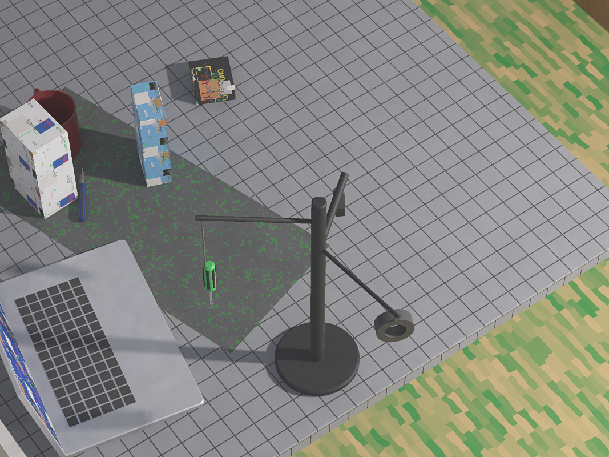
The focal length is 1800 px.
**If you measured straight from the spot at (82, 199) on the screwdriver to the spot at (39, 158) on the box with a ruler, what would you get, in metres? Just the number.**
0.16

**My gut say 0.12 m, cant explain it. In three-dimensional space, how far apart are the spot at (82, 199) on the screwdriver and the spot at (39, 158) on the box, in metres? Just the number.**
0.16

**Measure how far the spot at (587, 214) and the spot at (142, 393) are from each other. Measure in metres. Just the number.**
0.82

